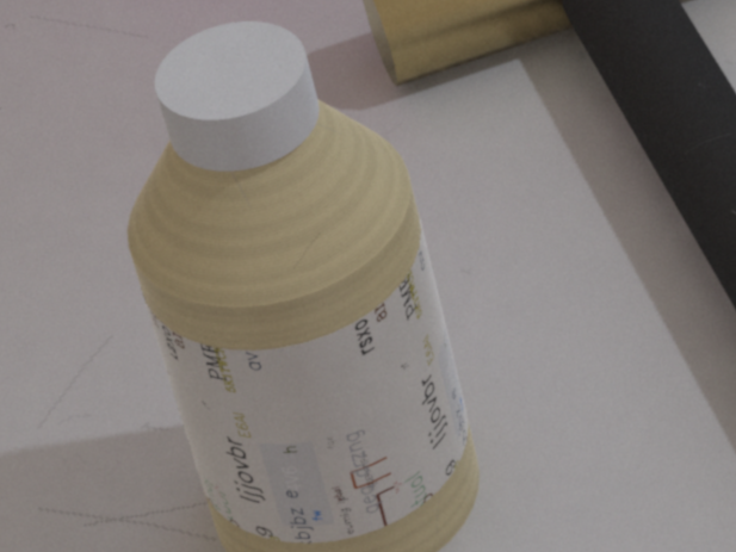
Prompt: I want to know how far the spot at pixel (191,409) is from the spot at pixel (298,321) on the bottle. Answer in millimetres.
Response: 42

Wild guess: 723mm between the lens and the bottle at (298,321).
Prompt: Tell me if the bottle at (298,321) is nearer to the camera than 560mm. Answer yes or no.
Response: no

